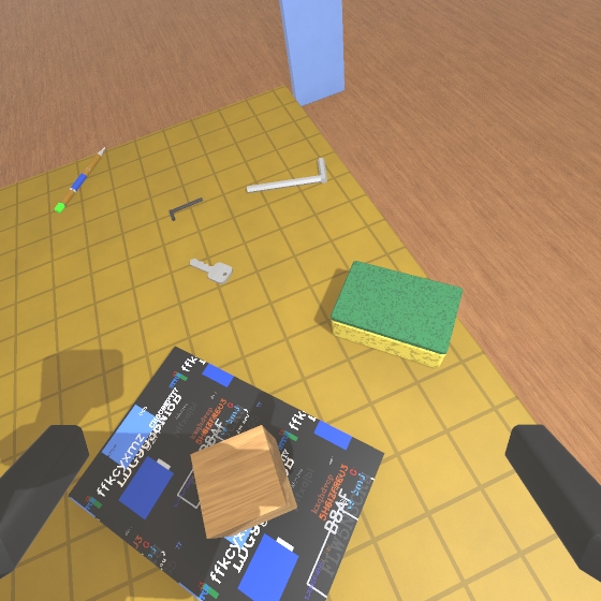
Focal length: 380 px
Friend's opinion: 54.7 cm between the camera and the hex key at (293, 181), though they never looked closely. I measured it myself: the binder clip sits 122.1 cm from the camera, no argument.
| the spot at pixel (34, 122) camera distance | 185 cm |
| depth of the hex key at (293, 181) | 40.6 cm |
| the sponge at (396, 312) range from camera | 28.1 cm |
